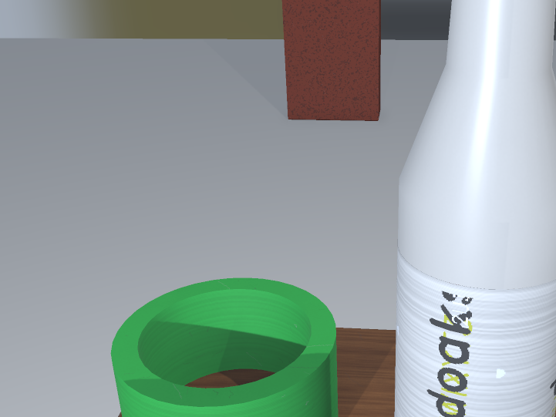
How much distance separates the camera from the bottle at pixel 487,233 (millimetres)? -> 207
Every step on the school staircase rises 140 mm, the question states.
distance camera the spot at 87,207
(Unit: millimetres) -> 2321
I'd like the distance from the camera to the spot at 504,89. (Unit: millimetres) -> 201
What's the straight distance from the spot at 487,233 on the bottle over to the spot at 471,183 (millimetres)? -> 16
